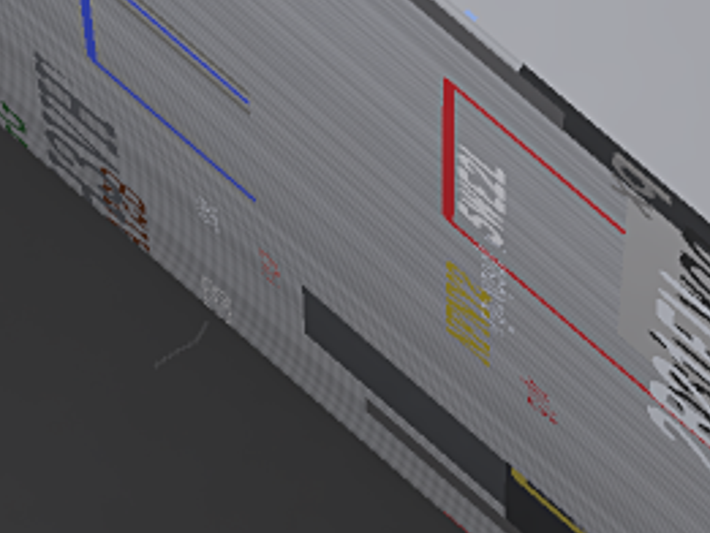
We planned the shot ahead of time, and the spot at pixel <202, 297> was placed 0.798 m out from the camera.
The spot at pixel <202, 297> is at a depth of 0.798 m.
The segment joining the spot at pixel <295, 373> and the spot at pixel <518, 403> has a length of 0.063 m.
